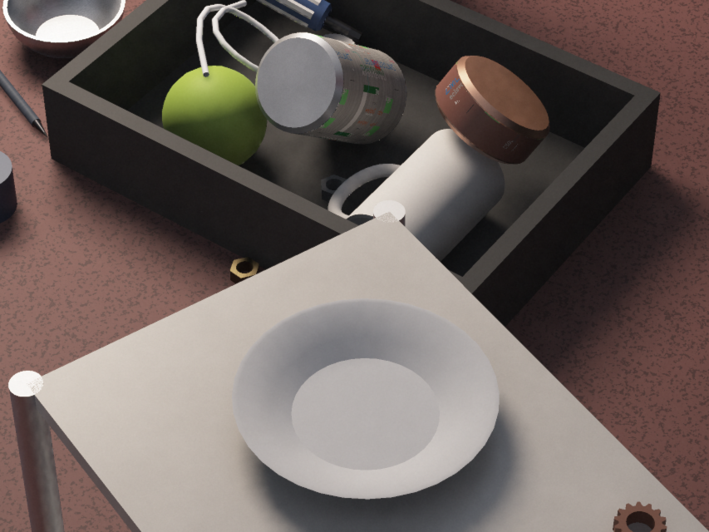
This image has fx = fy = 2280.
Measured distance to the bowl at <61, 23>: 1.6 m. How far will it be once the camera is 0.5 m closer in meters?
1.1 m
